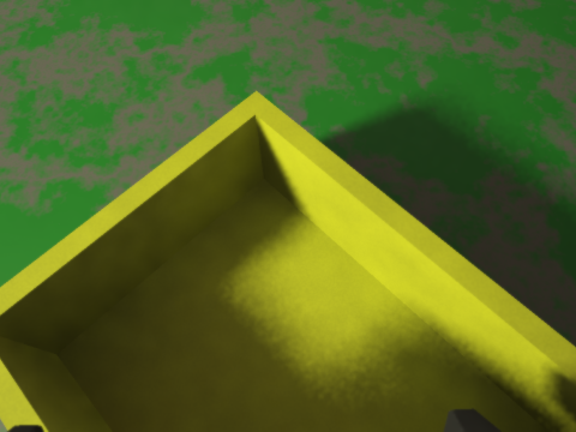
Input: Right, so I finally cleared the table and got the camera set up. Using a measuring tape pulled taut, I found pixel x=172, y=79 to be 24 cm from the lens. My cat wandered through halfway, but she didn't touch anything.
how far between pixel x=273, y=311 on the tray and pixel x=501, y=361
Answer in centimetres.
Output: 8.4
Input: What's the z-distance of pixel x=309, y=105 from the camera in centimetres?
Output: 23.1
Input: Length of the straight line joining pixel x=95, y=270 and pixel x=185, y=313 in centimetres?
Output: 4.1
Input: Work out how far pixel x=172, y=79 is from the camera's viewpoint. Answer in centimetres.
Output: 24
